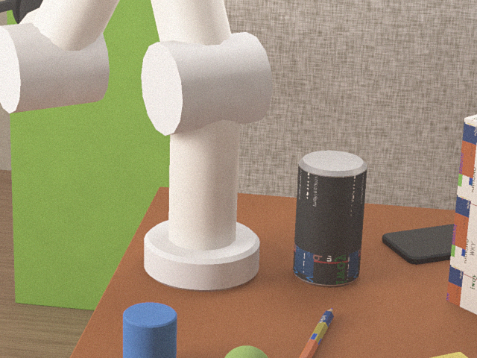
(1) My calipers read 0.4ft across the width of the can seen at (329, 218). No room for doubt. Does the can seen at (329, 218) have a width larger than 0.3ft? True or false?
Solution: True.
